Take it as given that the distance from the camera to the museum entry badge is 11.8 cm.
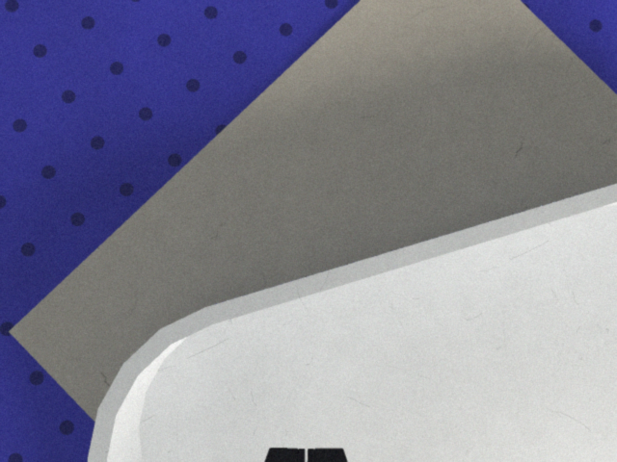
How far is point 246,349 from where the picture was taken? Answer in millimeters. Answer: It's about 278 millimeters away.
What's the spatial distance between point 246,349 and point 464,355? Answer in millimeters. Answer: The distance is about 105 millimeters.
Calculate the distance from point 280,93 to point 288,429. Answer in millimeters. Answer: The distance is about 165 millimeters.
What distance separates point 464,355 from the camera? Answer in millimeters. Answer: It's about 281 millimeters away.
